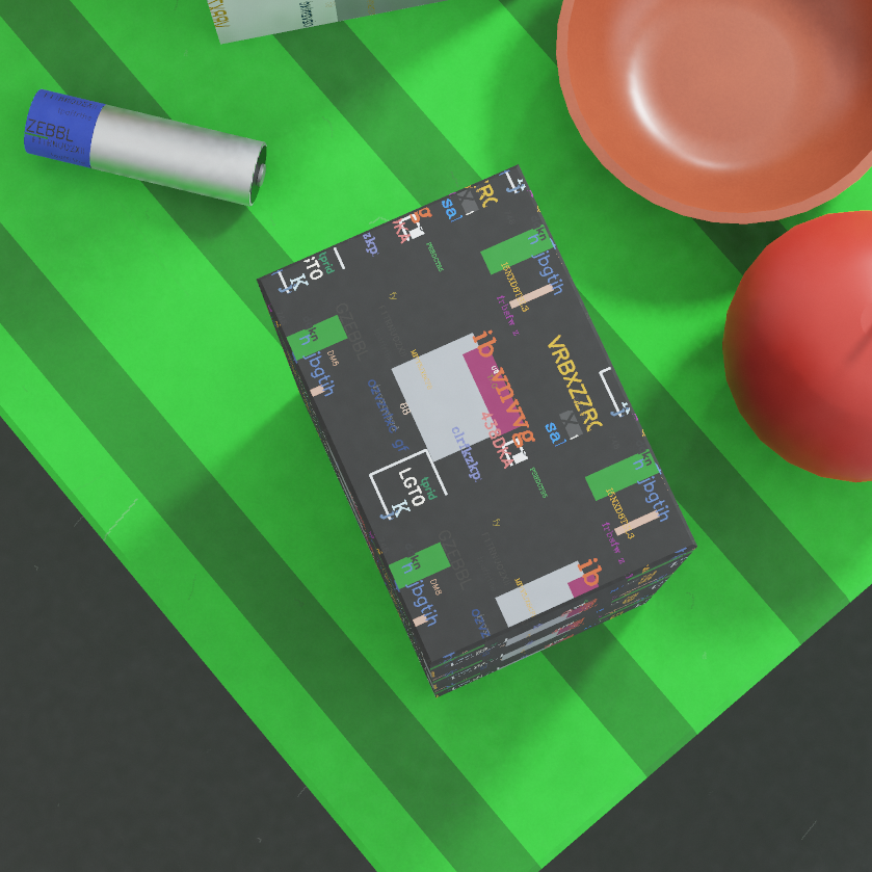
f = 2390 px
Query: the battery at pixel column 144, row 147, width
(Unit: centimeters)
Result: Approximately 1.8 centimeters.
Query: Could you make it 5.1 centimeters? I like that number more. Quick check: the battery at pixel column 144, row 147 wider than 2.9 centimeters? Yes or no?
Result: no
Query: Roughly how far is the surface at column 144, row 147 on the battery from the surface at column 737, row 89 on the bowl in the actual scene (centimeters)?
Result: Around 16.7 centimeters, point to point.
